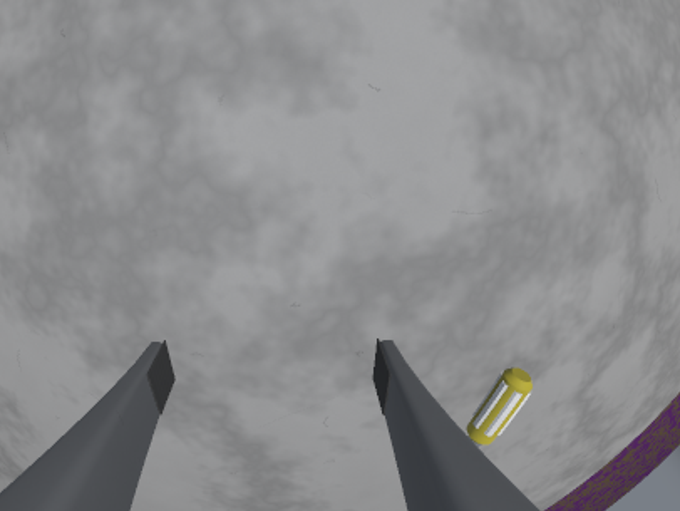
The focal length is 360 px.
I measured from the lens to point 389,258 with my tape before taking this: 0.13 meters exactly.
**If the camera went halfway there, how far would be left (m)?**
0.065m.

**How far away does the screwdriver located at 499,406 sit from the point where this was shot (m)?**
0.15m.

